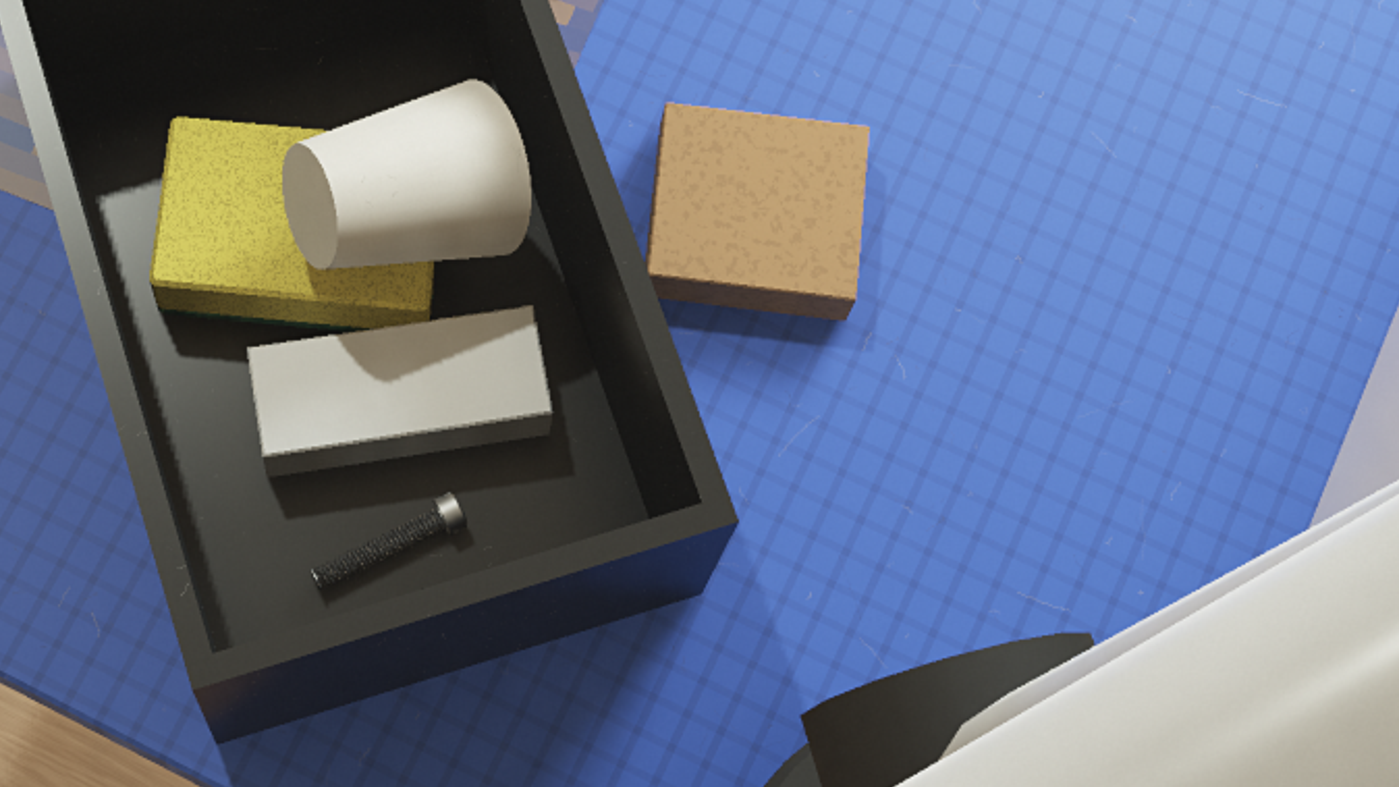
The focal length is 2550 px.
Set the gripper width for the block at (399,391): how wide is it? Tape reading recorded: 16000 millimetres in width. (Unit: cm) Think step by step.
16000 millimetres can't be right, so I'll go by the picture.
Distance from the camera ≈ 100.5 cm
Opposite edges: (391, 326), (410, 453)
Apparent span = √((410 − 391)² + (453 − 326)²) = 128 px
True span = distance from the camera × apparent span ÷ focal length = 100.5 × 128 ÷ 2550 = 5.0 cm
